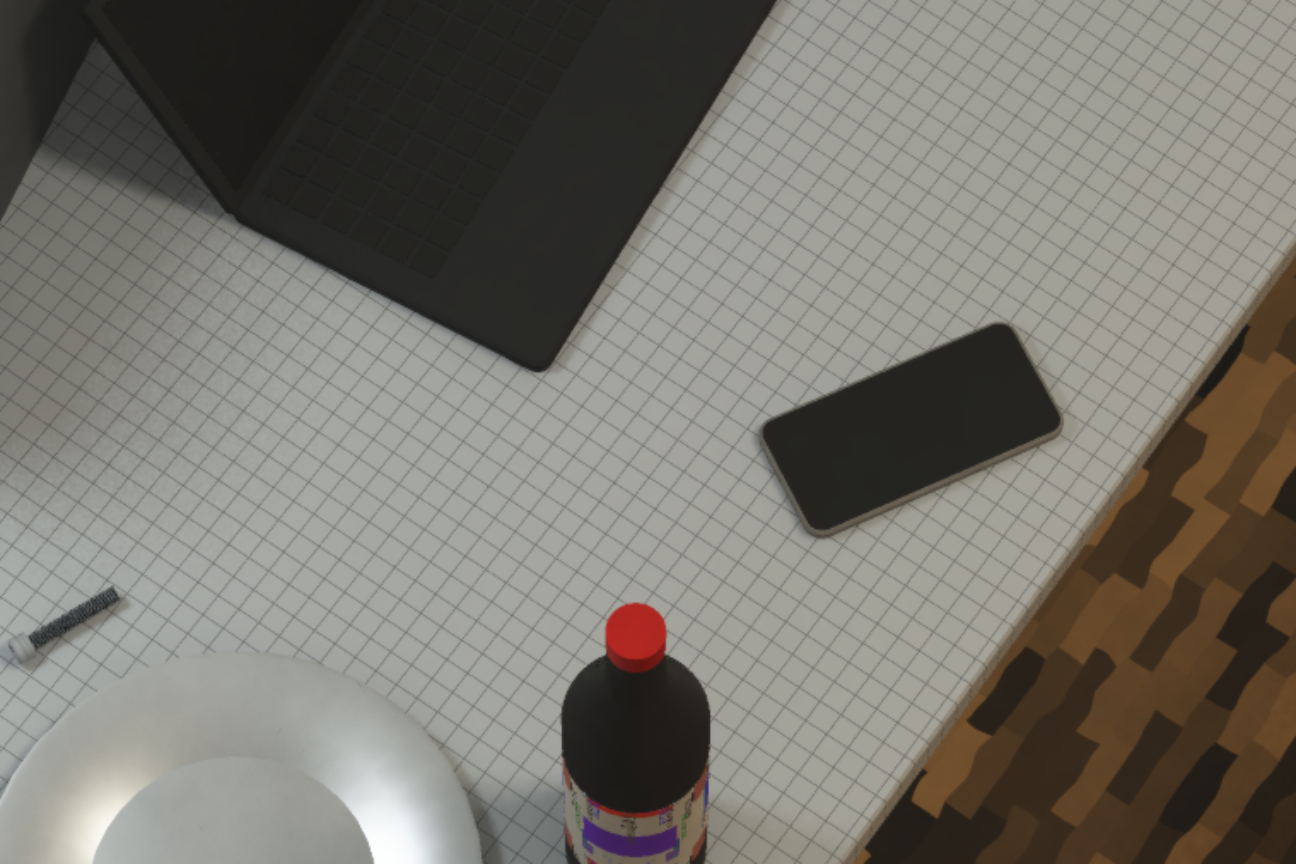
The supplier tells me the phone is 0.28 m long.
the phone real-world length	0.28 m
